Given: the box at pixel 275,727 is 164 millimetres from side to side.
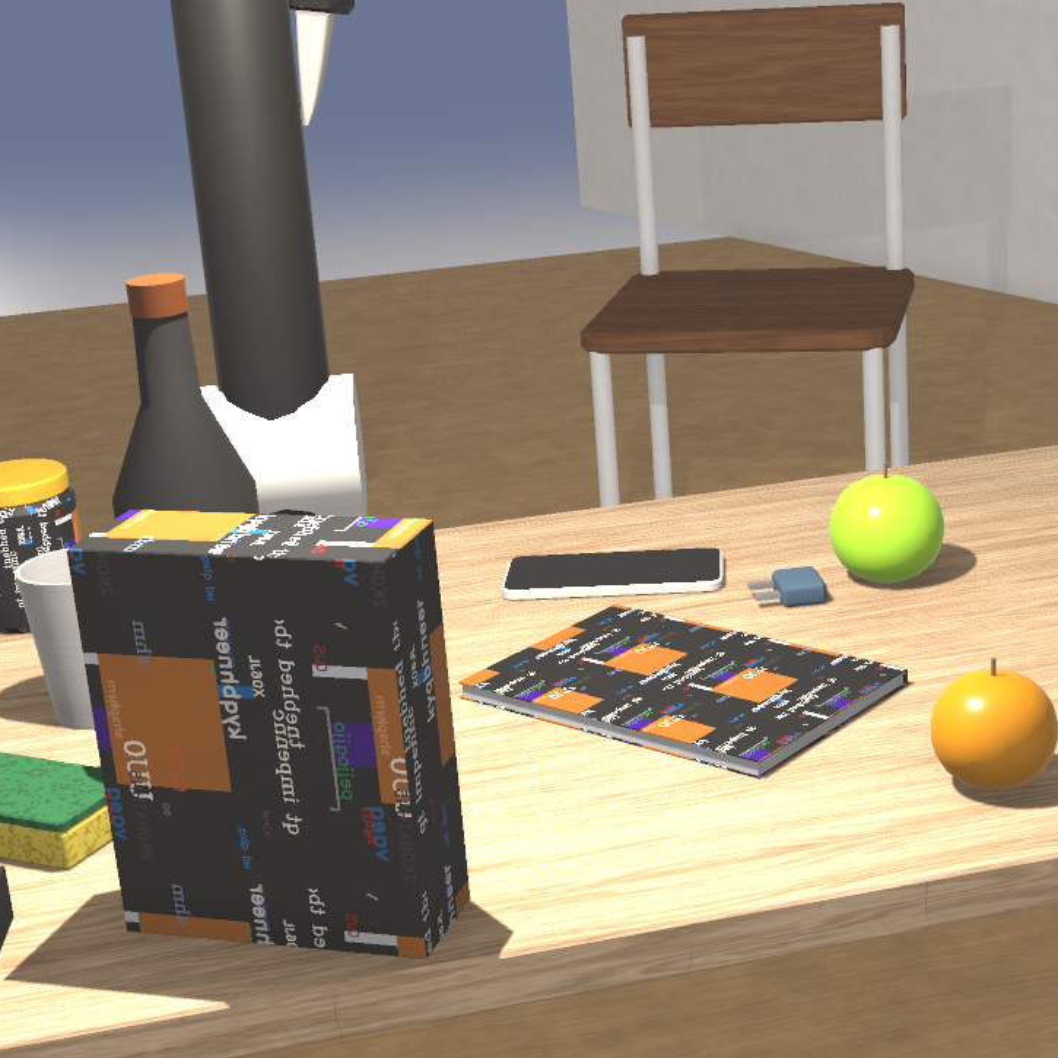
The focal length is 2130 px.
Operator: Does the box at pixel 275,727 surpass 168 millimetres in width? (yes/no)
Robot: No.
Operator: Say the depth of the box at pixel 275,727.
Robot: 961 millimetres.
